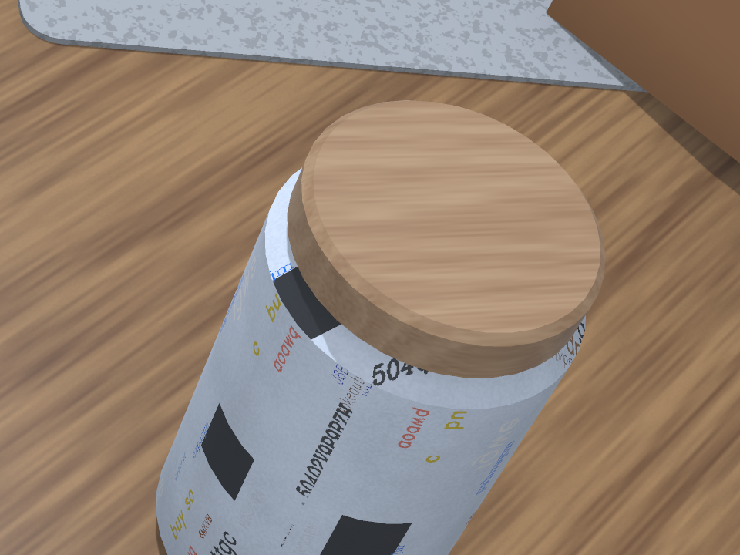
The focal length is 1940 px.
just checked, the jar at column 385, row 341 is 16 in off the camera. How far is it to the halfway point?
8 in.
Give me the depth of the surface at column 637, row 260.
24.8 in.
